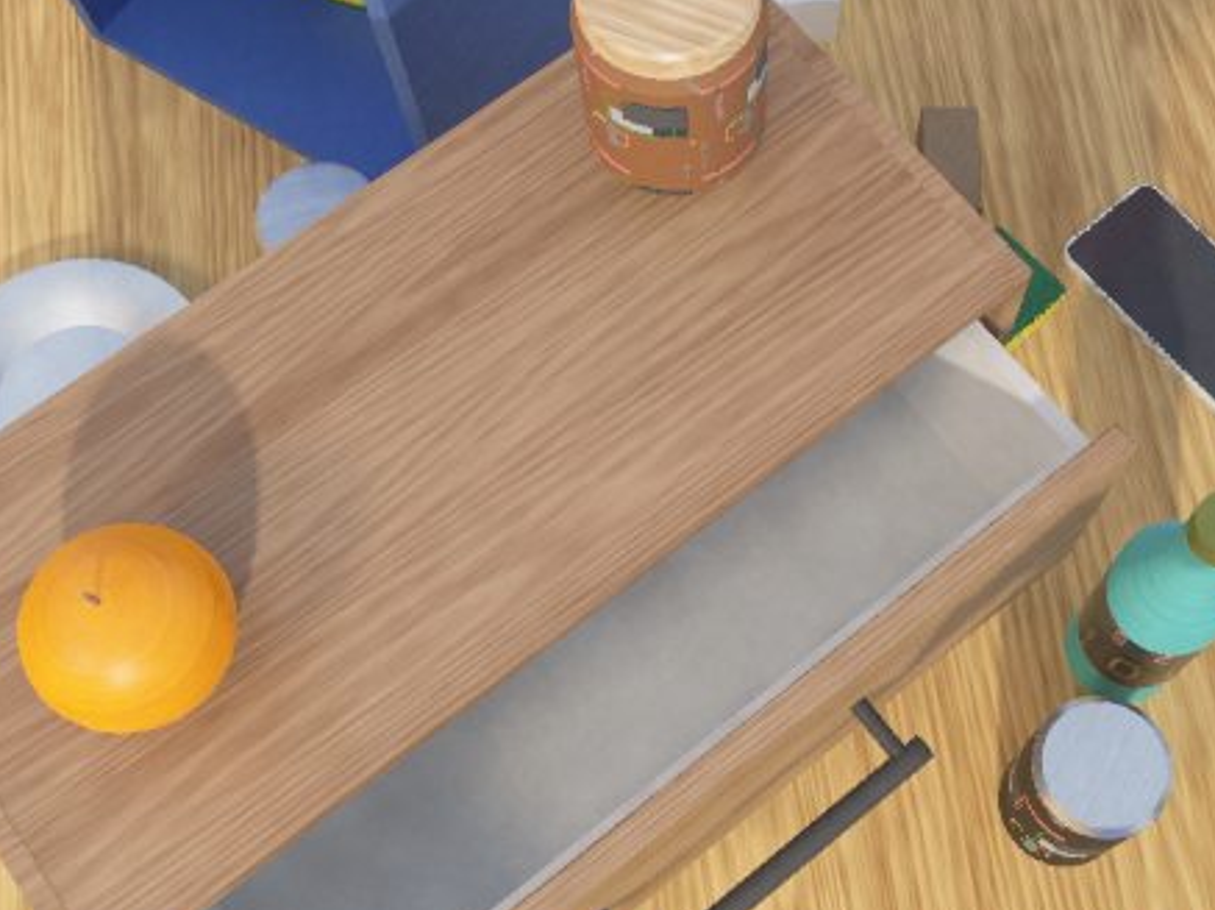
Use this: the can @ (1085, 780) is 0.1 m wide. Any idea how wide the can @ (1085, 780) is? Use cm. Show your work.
Actual size = 10.0 cm (your figure)
There's nothing to calculate: the width is 10.0 cm.
